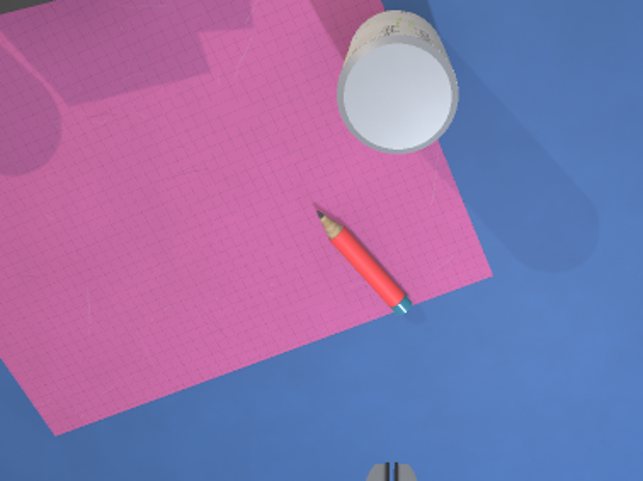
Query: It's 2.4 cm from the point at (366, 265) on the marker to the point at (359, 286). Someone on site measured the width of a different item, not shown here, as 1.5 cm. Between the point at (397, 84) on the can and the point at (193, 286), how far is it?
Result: About 21.8 cm.
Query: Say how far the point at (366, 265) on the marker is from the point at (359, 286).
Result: 2.4 cm.
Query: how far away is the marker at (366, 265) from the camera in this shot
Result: About 43.7 cm.
